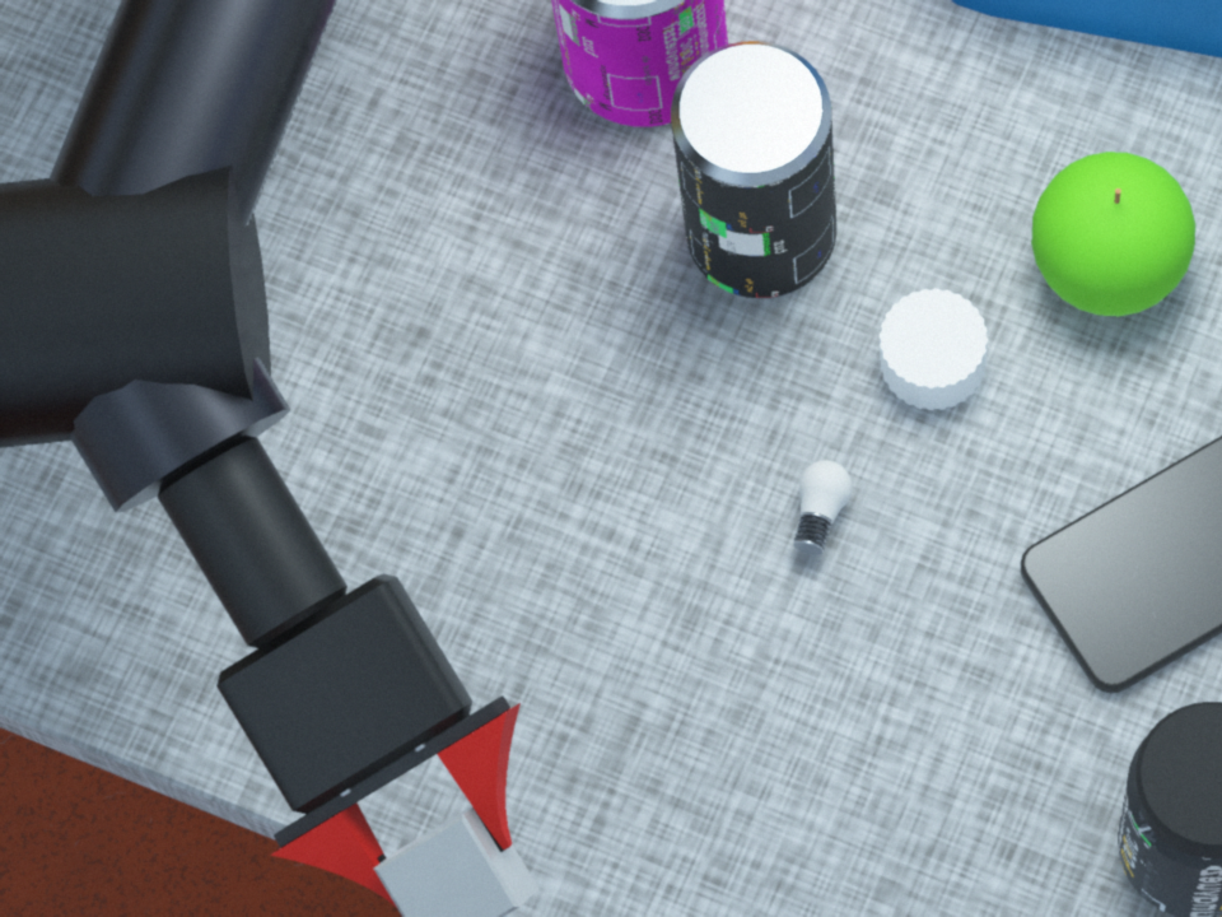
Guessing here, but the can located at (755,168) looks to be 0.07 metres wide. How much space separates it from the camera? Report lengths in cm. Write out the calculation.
Real size ≈ 6.4 cm
Edges: (677, 173), (832, 166)
Size in pixels = √((832 − 677)² + (173 − 166)²) = 155 px
Focal length ≈ 3850 px
Distance = focal length × real size ÷ size in pixels = 3850 × 6.4 ÷ 155 = 159.0 cm
